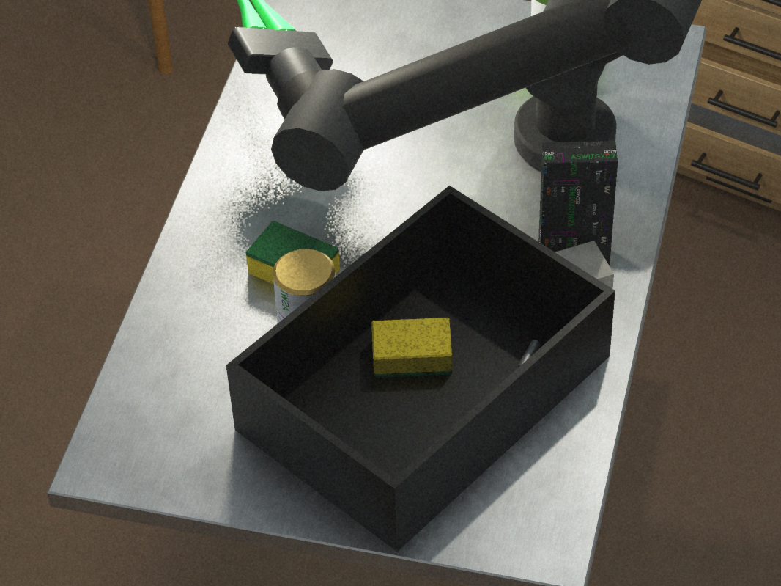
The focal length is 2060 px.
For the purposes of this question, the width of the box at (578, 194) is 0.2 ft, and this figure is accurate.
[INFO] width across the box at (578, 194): 0.2 ft.
